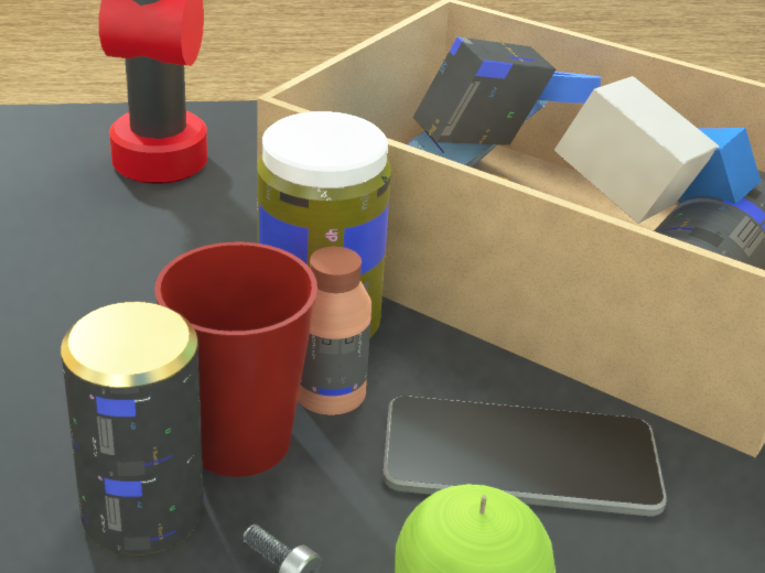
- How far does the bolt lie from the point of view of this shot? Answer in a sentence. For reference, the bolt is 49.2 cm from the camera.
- The camera is separated from the bolt by 49.2 cm.
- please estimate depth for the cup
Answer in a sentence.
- The camera sees the cup at a depth of 49.9 cm.
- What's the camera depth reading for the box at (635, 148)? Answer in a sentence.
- The depth of the box at (635, 148) is 62.1 cm.
